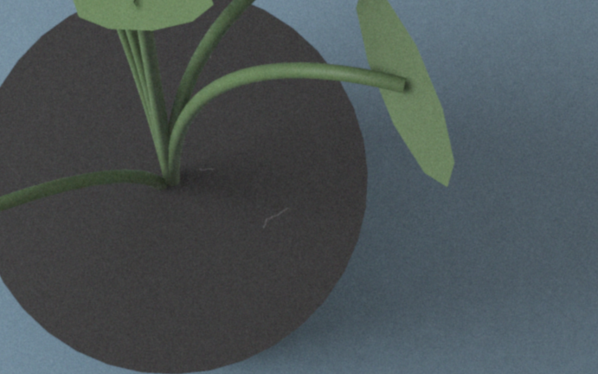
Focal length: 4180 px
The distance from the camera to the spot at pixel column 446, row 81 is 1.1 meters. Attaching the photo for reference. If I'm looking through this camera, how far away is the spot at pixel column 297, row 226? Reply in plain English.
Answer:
1.01 meters.
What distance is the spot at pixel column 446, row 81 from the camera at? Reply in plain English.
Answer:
That's 1.1 meters.
